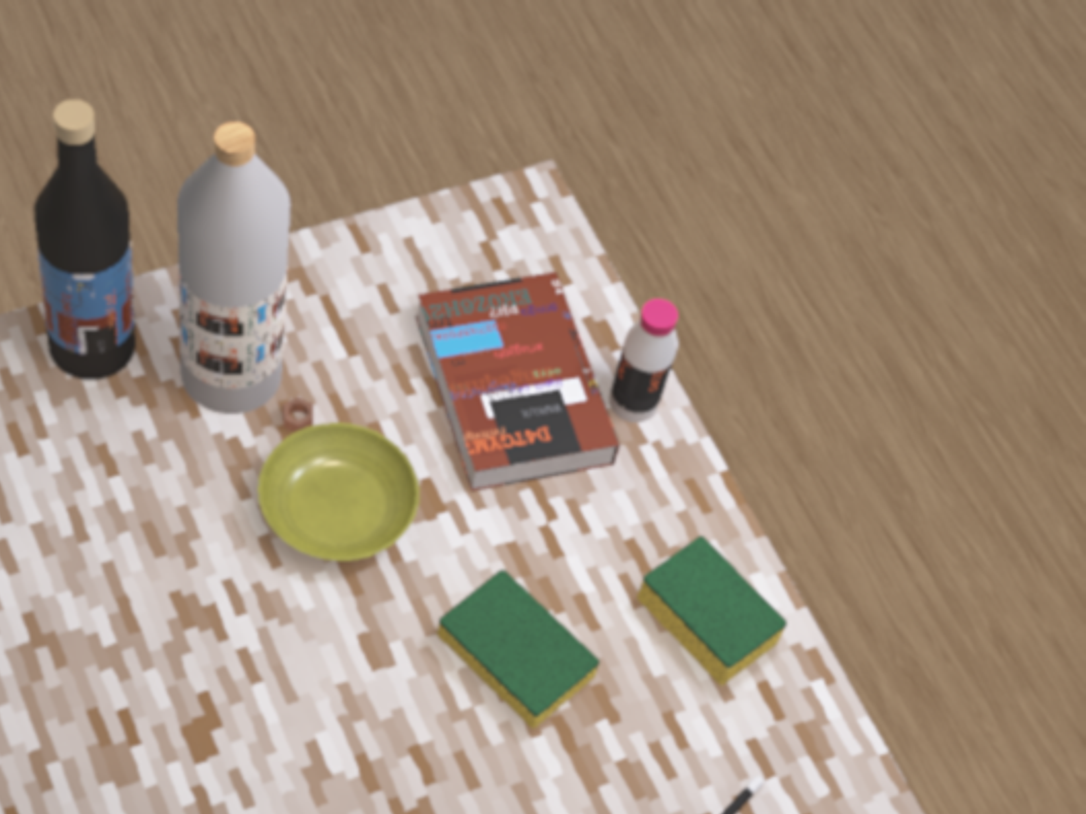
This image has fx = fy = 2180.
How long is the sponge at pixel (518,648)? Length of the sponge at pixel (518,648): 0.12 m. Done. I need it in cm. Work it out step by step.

Actual span = 12.0 cm (from the question)
Answer: 12.0 cm
